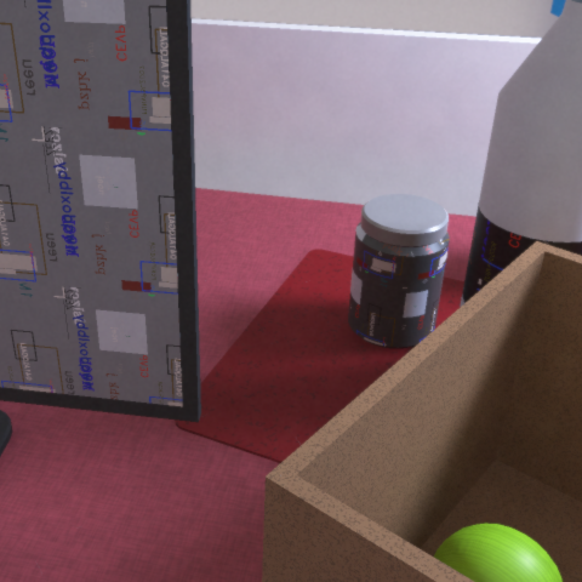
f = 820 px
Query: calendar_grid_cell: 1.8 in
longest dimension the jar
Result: Along its longest axis, the jar measures 5 in.
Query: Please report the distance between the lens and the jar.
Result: The range from the camera to the jar is 25.2 in.
